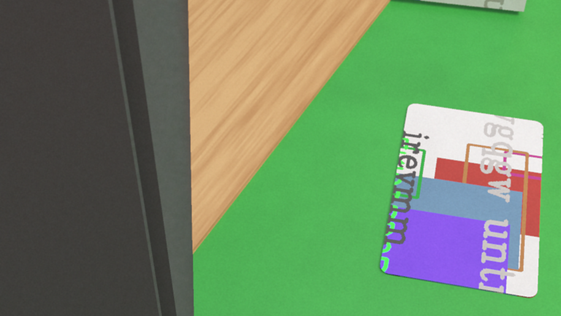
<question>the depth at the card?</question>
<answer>The camera is 359 mm from the card.</answer>
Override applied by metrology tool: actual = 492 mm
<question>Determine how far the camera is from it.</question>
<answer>The camera is 492 mm from the card.</answer>
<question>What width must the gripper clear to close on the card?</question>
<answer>74 mm</answer>
